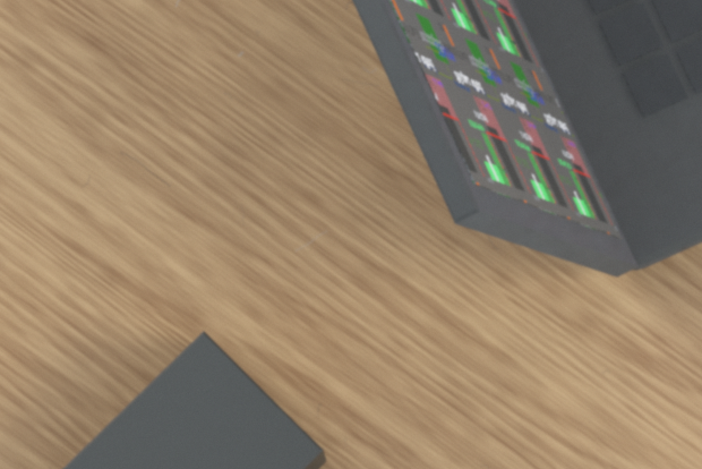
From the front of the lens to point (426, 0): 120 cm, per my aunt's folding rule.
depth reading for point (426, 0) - 120 cm.
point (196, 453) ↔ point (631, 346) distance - 15 cm.
